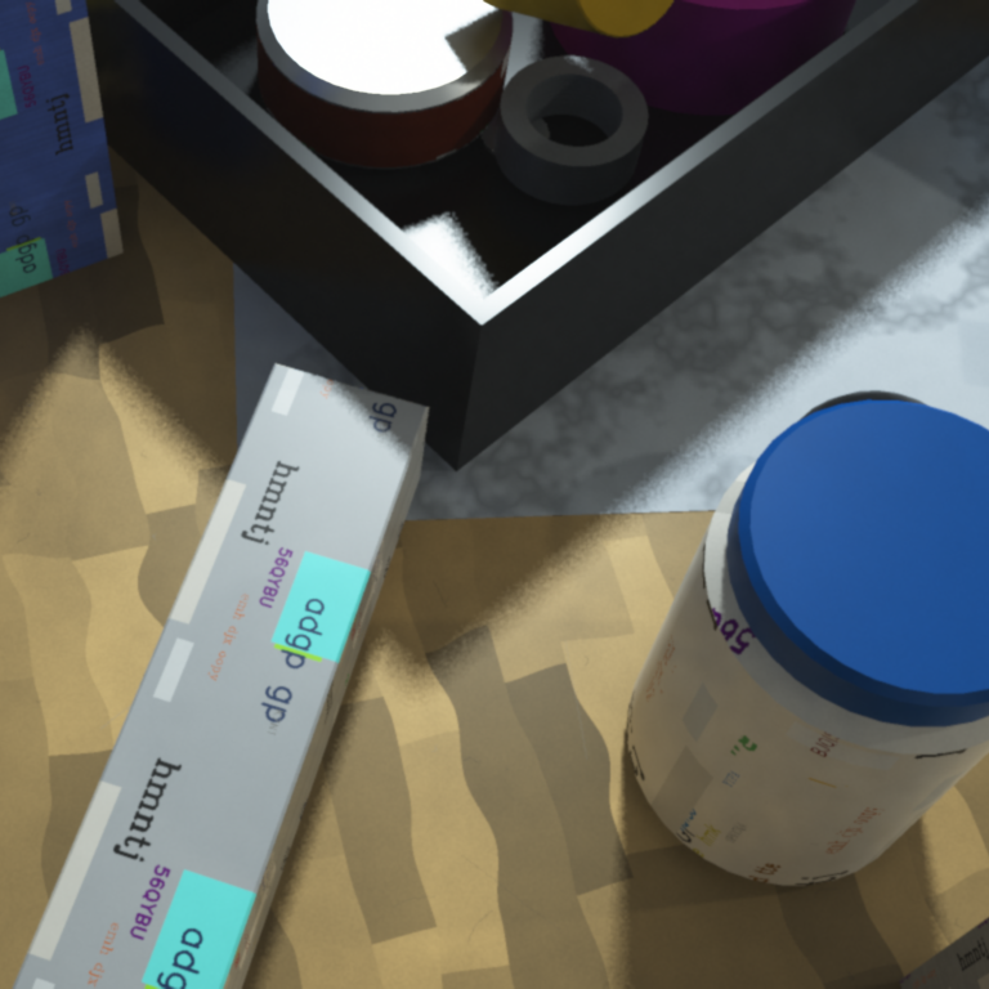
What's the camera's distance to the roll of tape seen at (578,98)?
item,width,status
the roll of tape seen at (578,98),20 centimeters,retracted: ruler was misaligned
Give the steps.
True span ≈ 4.7 cm
Opposite edges: (499, 118), (641, 142)
Apparent span = sqrt((641 - 499)^2 + (142 - 118)^2) = 144 px
Focal length ≈ 1590 px
Depth = focal length * true span / apparent span = 1590 * 4.7 / 144 = 51.9 cm
